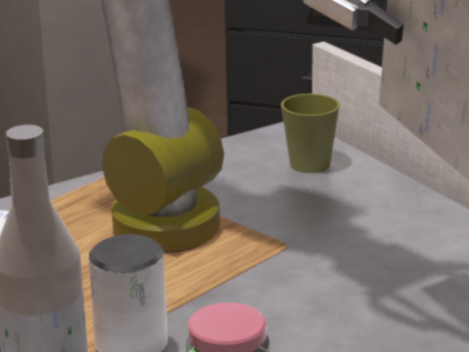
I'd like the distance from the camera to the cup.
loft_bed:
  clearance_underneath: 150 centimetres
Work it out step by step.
True size ≈ 6.3 cm
Edge pixels: (285, 133), (335, 133)
Apparent size = 335 − 285 = 50 px
Focal length ≈ 1280 px
Depth = focal length × true size ÷ apparent size = 1280 × 6.3 ÷ 50 = 161.3 cm
